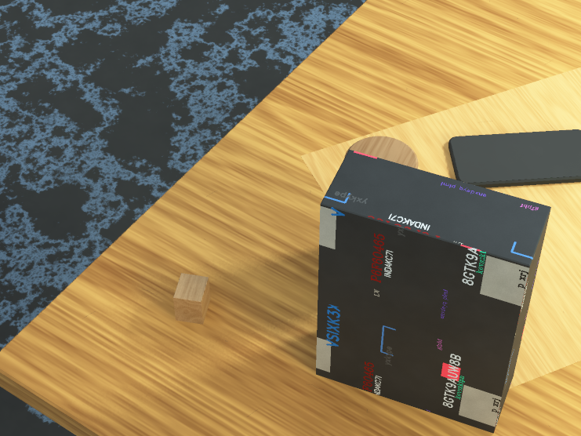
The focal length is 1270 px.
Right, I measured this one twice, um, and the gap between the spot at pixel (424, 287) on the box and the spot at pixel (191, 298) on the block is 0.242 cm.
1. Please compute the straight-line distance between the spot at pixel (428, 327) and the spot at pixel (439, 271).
approx. 0.069 m
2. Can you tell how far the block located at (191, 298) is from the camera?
approx. 1.105 m
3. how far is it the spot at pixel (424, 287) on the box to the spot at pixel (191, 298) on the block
I think there's been a mix-up: it looks like 0.242 m, not 0.242 cm.
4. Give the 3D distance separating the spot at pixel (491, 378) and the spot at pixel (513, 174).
approx. 0.299 m
